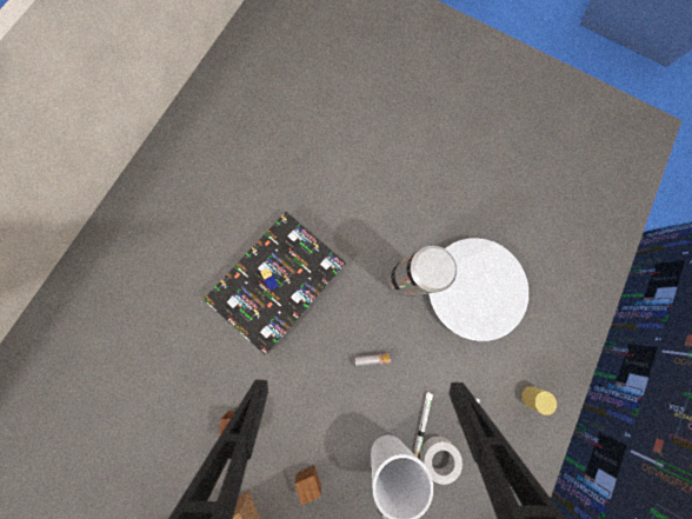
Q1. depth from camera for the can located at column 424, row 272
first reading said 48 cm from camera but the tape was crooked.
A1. 34.3 cm

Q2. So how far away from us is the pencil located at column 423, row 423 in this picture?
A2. 43.9 cm

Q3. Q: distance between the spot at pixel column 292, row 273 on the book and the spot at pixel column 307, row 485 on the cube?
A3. 27.5 cm

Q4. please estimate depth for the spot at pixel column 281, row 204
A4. 48.2 cm

